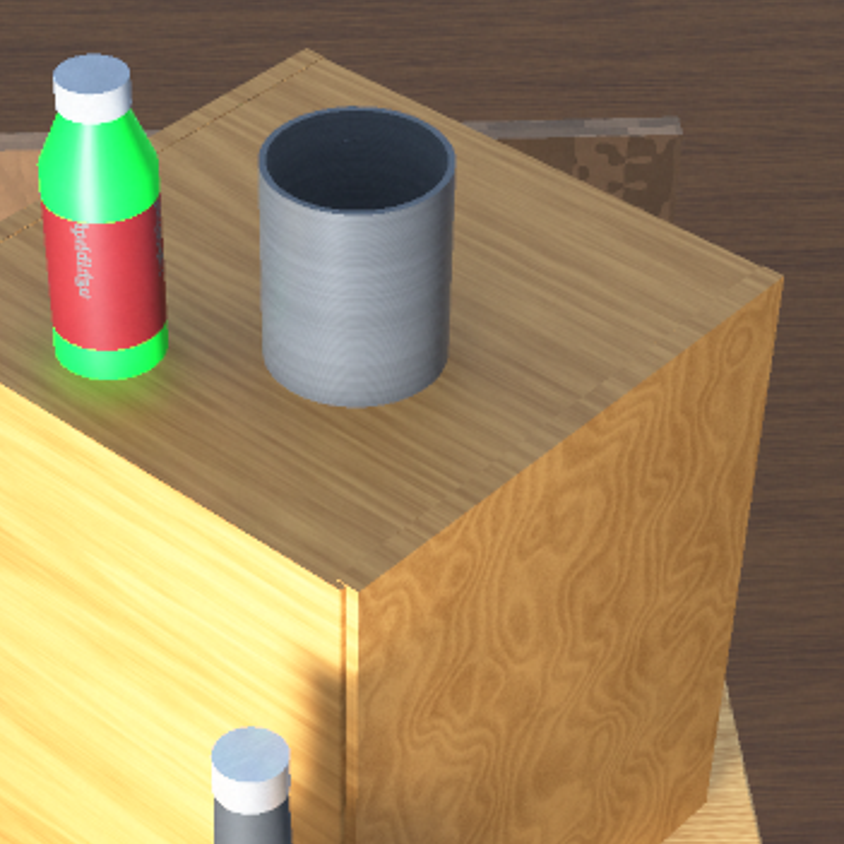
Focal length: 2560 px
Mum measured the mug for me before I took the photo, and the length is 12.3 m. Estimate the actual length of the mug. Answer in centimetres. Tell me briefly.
It looks closer to 12.3 cm, so I'd double-check that 12.3 m.
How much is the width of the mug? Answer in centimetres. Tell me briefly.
My estimate is 7.6 cm.
